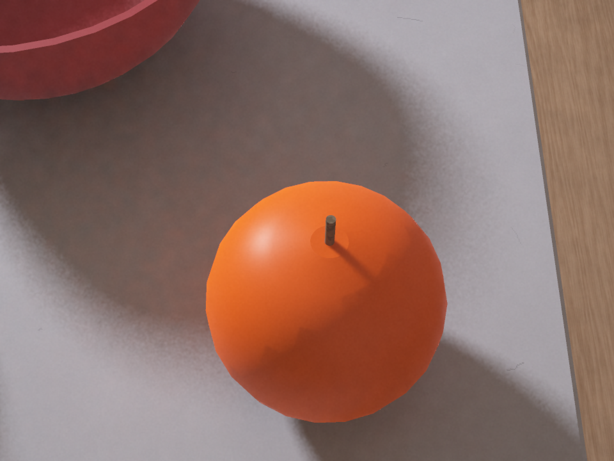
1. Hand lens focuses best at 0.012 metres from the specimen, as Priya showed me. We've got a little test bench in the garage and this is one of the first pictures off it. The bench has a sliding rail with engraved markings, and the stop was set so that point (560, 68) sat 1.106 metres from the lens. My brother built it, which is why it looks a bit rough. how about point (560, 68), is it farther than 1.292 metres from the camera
nope
